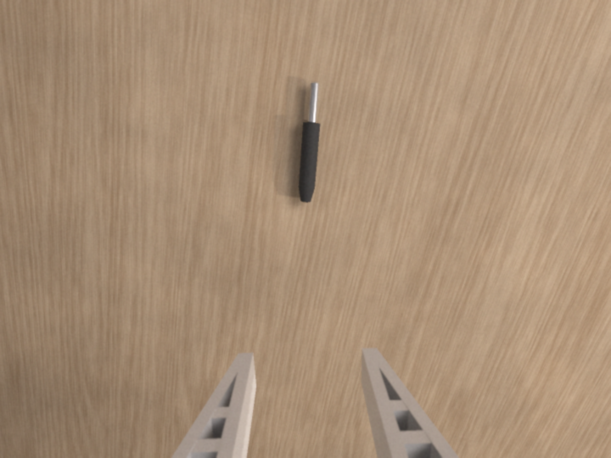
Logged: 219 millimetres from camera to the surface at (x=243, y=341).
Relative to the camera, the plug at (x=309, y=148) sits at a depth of 173 millimetres.
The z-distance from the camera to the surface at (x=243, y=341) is 219 millimetres.
